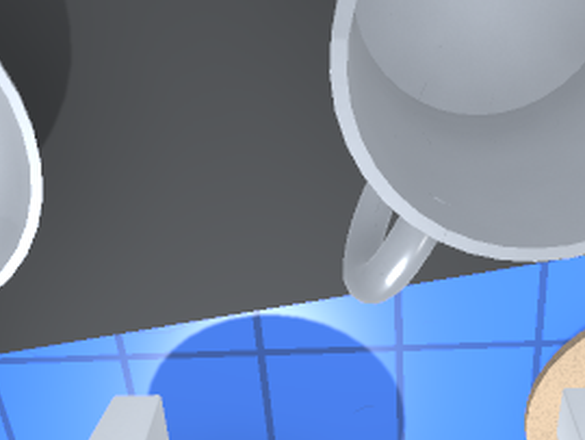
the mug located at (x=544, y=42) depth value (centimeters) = 21
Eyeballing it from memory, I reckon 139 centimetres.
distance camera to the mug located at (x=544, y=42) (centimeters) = 21
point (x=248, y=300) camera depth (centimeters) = 26
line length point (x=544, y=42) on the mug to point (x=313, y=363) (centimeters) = 13
